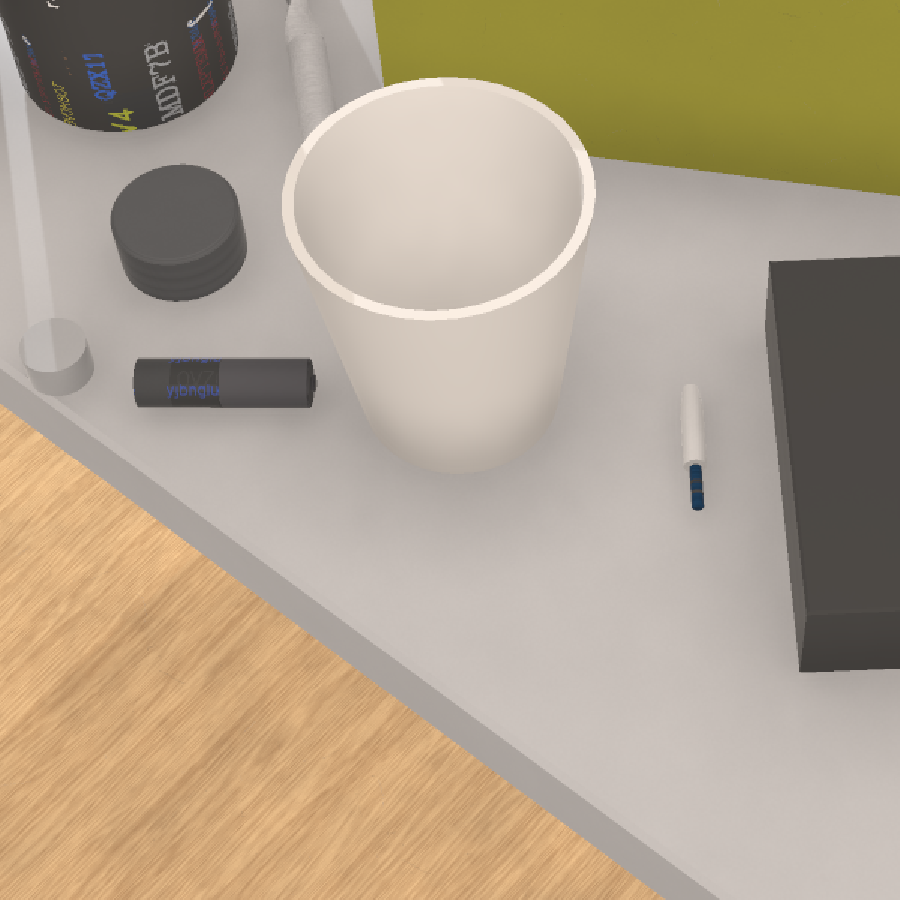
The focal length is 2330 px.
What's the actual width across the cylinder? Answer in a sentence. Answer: I'd estimate 3.7 centimeters.
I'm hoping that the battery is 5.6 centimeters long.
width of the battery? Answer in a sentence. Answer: It measures about 1.4 centimeters.
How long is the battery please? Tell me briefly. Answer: Looks like 5.2 centimeters.
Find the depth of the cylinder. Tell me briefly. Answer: 68.1 centimeters, roughly.
